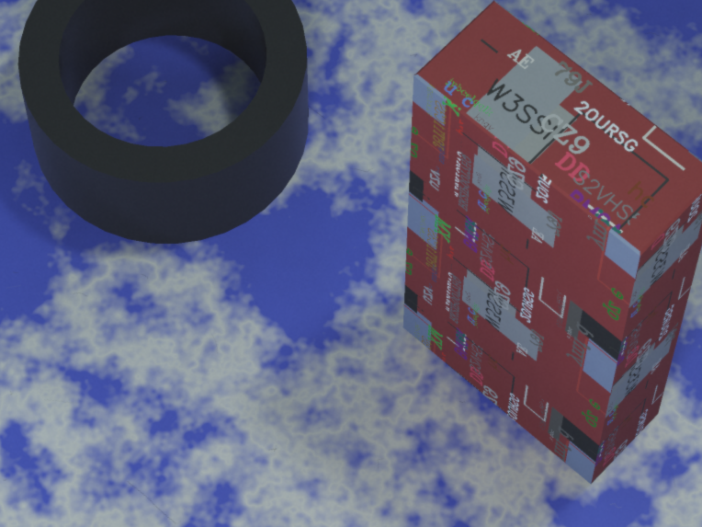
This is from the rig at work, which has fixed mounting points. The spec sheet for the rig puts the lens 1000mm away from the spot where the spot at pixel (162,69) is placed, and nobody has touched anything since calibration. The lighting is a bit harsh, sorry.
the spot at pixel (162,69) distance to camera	1000mm.
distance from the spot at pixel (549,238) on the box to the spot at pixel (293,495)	167mm.
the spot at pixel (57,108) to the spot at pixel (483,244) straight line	179mm.
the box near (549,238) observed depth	806mm.
